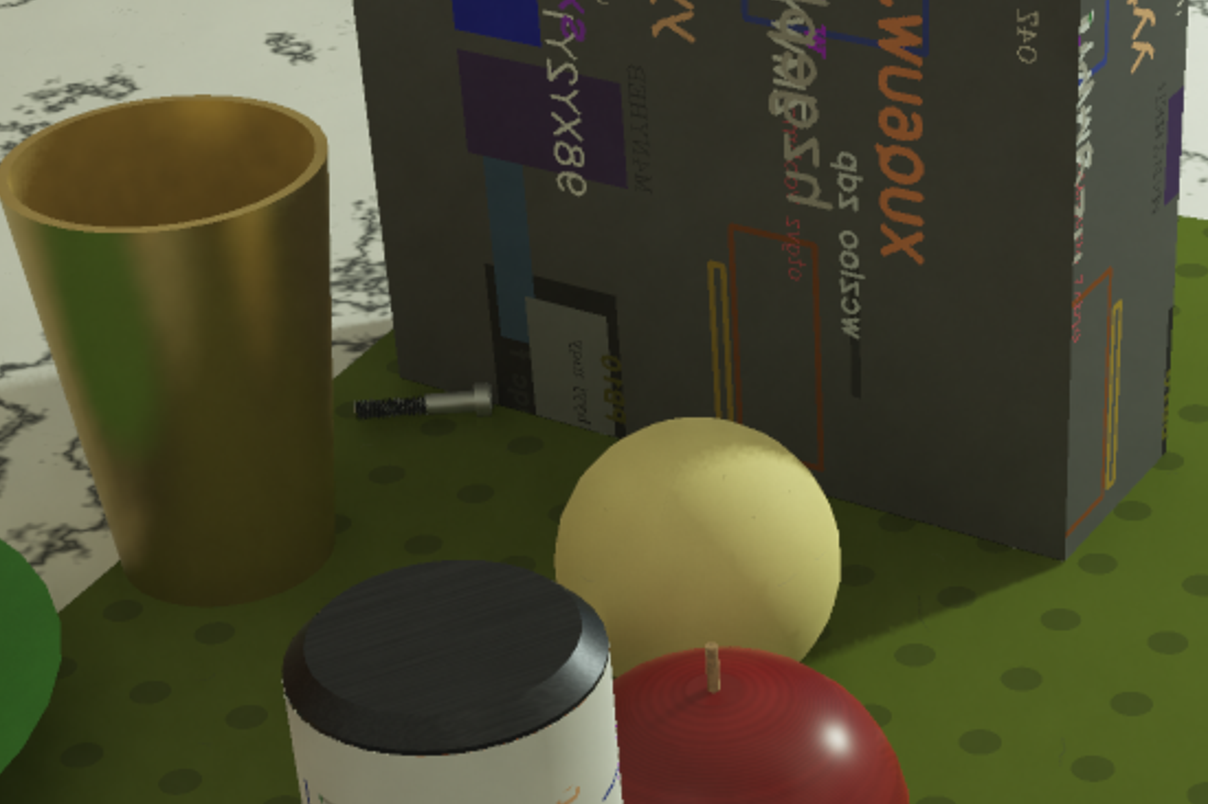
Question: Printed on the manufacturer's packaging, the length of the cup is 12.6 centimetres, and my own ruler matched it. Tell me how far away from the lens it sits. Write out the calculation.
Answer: True span ≈ 12.6 cm (your figure)
Opposite edges: (161, 98), (170, 603)
Span in pixels = √((170 − 161)² + (603 − 98)²) = 505 px
Focal length ≈ 2810 px
Distance from the camera = focal length × true span / span in pixels = 2810 × 12.6 / 505 = 70.1 cm
